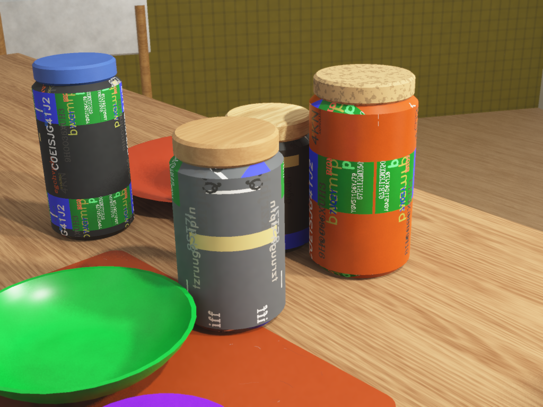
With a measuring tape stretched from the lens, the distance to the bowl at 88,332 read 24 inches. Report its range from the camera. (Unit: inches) 24 inches
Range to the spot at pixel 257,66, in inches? 180.8 inches
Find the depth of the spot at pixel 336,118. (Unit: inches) 25.4 inches
